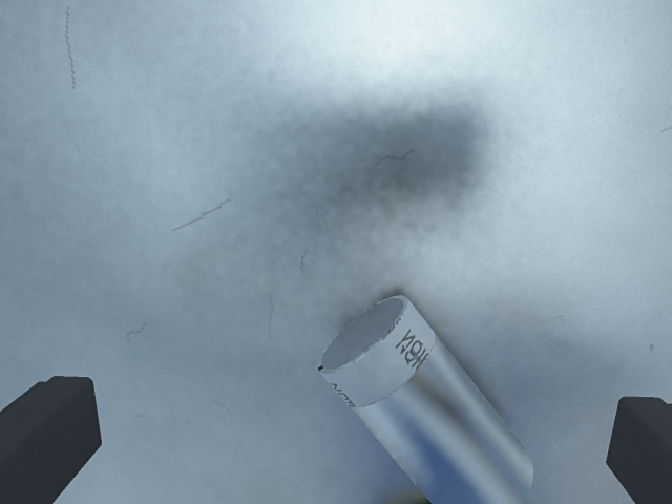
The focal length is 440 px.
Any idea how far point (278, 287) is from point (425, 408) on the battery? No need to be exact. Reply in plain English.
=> Around 5 cm, point to point.
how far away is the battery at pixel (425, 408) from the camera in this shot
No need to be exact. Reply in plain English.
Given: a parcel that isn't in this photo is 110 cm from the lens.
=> Roughly 9 cm from the viewpoint.
